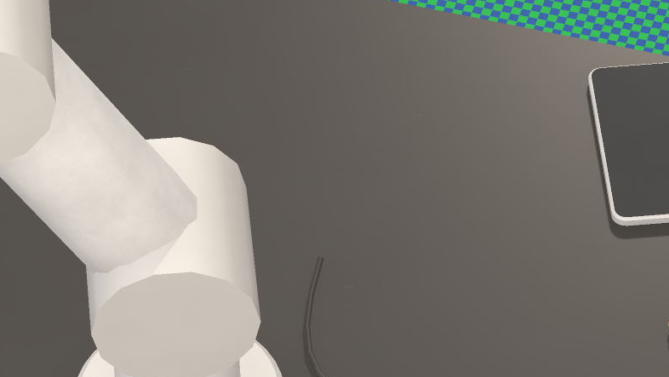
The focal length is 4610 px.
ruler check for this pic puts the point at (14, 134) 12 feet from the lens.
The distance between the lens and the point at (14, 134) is 12 feet.
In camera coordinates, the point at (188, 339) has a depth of 12.7 feet.
